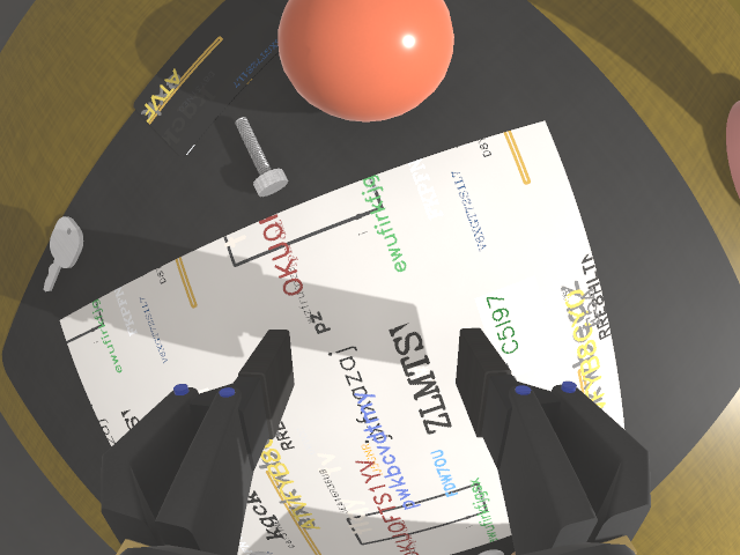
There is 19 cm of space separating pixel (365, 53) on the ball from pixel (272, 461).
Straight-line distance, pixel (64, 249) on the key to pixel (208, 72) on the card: 14 cm.
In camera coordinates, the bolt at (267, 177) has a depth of 15 cm.
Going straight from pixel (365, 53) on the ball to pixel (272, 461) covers 19 cm.
